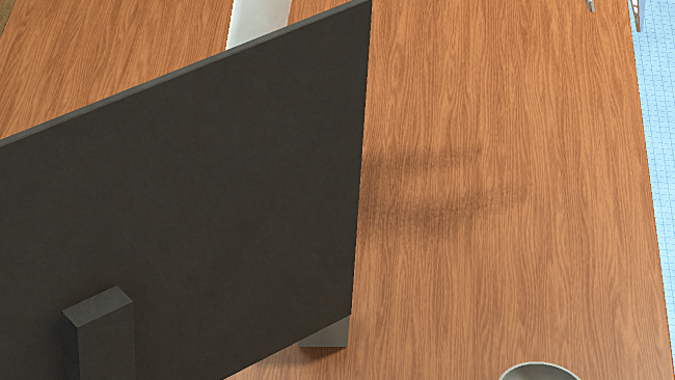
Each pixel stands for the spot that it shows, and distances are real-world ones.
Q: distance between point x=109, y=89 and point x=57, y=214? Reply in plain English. Measured in 3D, the distance from point x=109, y=89 to point x=57, y=214 is 0.81 metres.
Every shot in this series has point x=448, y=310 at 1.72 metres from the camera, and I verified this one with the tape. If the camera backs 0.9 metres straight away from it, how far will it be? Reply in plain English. That would be 2.62 metres.
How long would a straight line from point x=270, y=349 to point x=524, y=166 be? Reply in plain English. In the real scene, point x=270, y=349 and point x=524, y=166 are separated by 0.51 metres, point to point.
